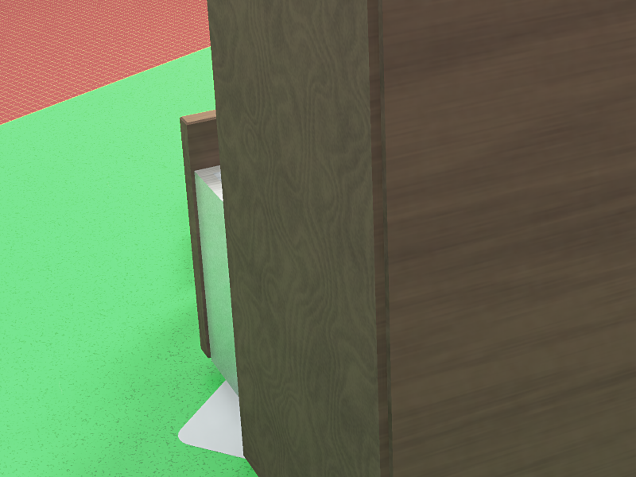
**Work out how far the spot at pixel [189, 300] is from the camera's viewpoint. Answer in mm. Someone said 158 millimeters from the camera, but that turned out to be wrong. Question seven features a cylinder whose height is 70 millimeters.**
945

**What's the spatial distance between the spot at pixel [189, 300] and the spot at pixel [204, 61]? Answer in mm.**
447

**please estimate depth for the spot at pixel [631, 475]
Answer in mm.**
662

